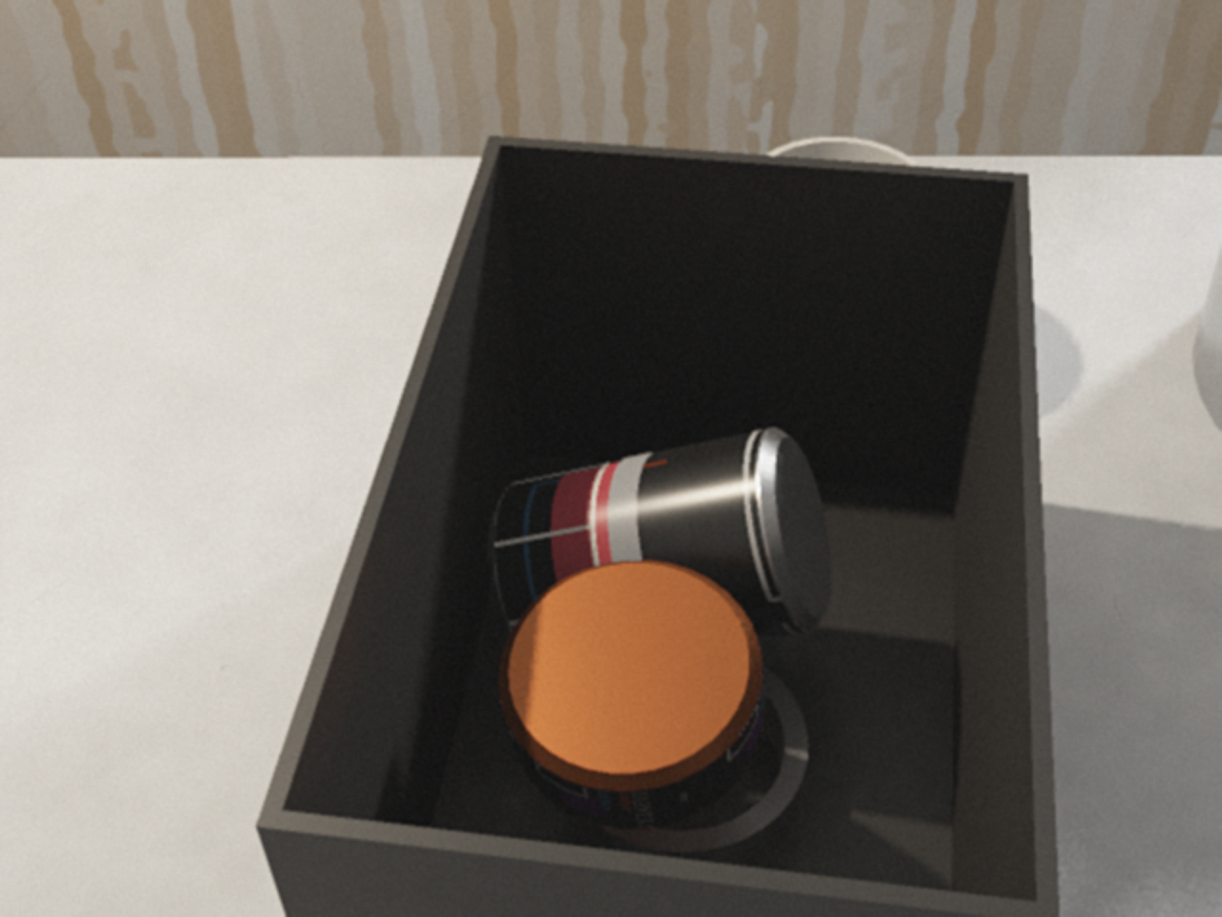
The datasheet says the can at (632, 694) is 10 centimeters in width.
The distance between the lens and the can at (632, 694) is 63 centimeters.
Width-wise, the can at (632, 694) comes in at 10 centimeters.
